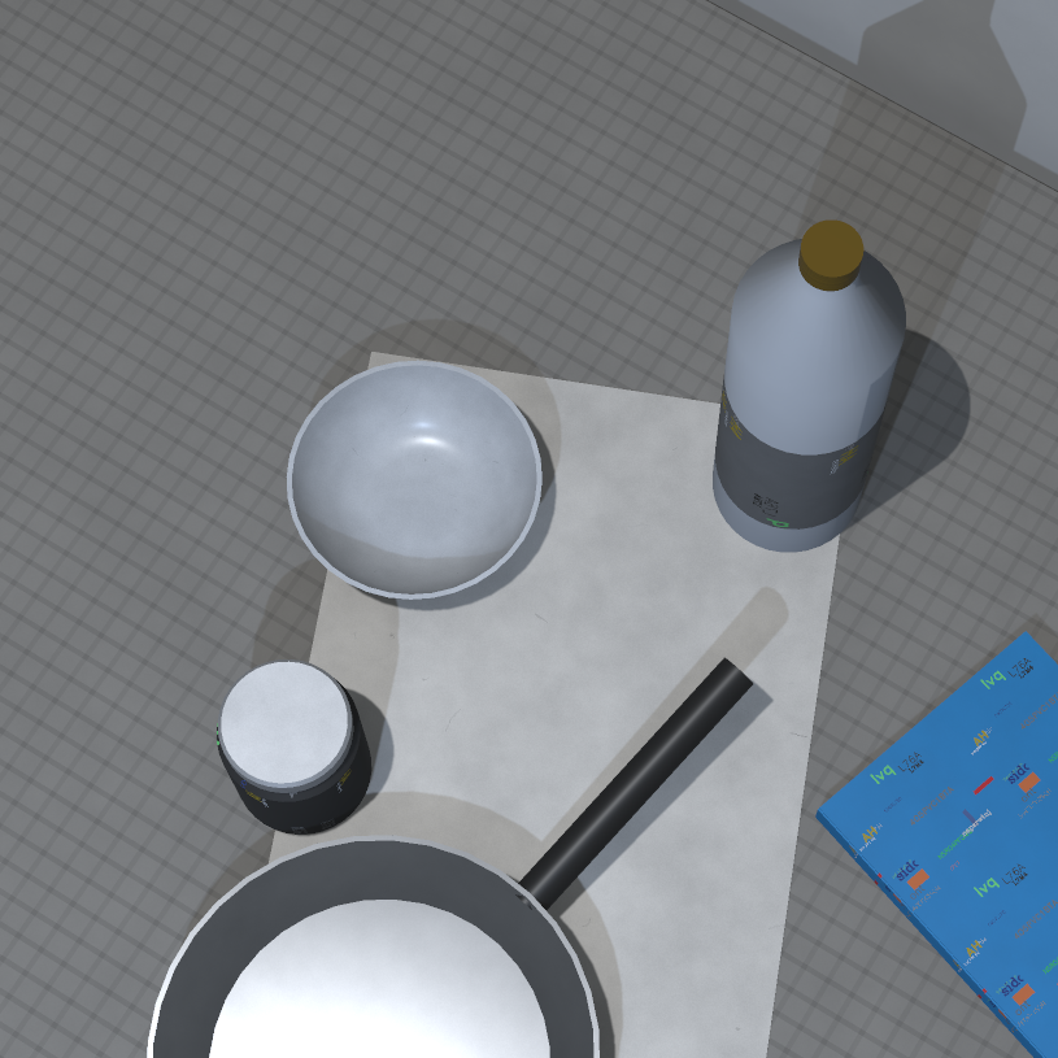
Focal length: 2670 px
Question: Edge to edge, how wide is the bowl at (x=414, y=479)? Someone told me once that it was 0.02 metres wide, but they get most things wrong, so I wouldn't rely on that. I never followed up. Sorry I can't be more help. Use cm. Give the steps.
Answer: Depth ≈ 152.2 cm
Edges: (287, 480), (541, 480)
Apparent size = 541 − 287 = 254 px
Actual size = depth × apparent size ÷ focal length = 152.2 × 254 ÷ 2670 = 14.5 cm
